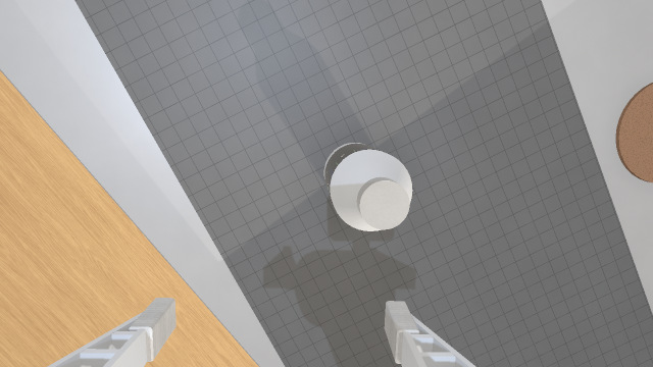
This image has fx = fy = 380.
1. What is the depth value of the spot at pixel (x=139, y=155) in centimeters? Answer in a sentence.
It's roughly 35.2 cm from the lens.
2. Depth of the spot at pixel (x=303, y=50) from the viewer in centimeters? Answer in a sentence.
The camera is 34.5 cm from the spot at pixel (x=303, y=50).
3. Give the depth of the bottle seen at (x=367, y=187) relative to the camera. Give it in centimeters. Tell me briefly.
About 22.7 cm from the camera.
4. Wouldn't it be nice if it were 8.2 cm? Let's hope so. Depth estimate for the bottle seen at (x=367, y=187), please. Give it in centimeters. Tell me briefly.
22.7 cm or so.
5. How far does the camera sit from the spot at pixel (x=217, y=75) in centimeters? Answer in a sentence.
I'd estimate 34.4 cm.
